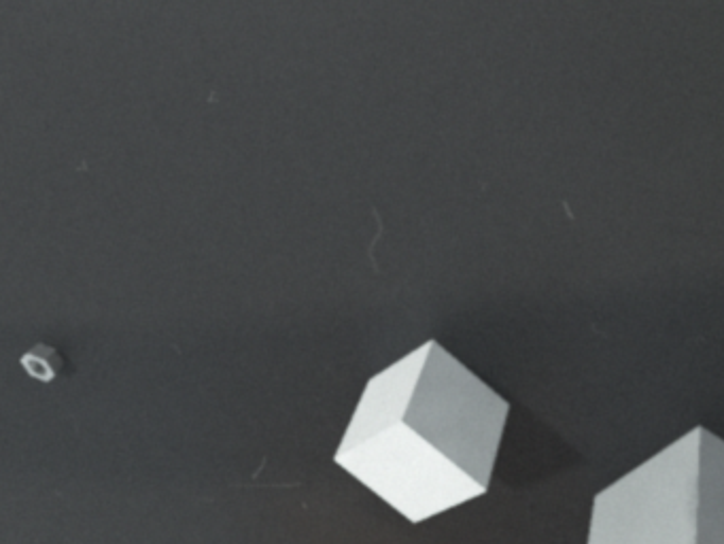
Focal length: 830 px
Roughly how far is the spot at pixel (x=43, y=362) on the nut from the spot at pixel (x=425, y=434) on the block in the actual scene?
Approx. 16.6 centimeters.
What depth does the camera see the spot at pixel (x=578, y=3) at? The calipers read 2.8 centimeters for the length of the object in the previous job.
Approx. 17.3 centimeters.
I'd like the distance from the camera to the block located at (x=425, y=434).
Approx. 23.3 centimeters.
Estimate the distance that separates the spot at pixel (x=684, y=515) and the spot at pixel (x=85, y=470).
Approx. 26.5 centimeters.
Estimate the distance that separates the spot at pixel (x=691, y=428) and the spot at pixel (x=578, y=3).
Approx. 13.2 centimeters.
